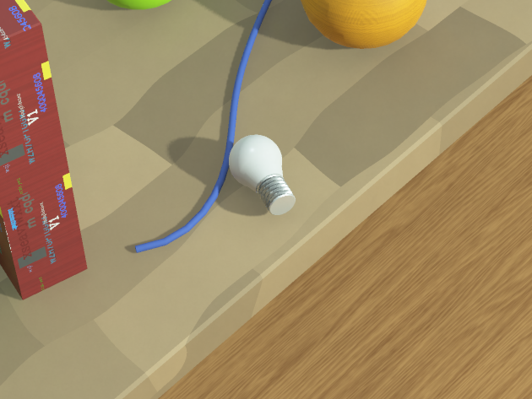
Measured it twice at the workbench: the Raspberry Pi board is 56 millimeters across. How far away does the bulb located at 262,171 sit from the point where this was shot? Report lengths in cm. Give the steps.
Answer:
Actual size: about 2.5 cm
Opposite edges: (251, 188), (281, 157)
Size in the image = sqrt((281 - 251)^2 + (188 - 157)^2) = 43 px
Focal length: about 1700 px
Distance = focal length * actual size / size in the image = 1700 * 2.5 / 43 = 98.8 cm
